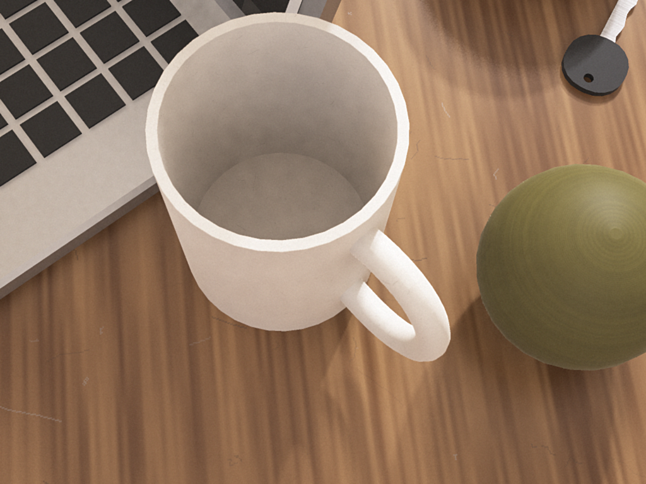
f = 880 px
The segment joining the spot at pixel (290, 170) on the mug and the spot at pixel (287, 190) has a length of 0.8cm.
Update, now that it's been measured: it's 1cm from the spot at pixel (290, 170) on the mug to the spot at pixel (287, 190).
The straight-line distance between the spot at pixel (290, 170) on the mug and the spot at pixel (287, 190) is 1cm.
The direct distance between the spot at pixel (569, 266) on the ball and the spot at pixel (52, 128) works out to 23.1cm.
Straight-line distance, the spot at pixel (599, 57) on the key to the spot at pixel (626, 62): 1.3cm.
